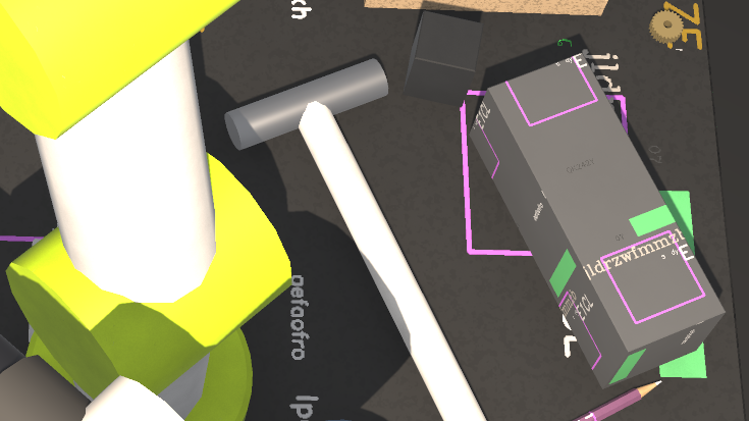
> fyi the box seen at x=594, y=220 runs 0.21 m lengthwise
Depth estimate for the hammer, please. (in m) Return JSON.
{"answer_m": 1.48}
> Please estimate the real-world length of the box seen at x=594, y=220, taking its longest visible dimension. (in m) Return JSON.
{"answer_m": 0.21}
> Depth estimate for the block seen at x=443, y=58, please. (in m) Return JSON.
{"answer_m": 1.51}
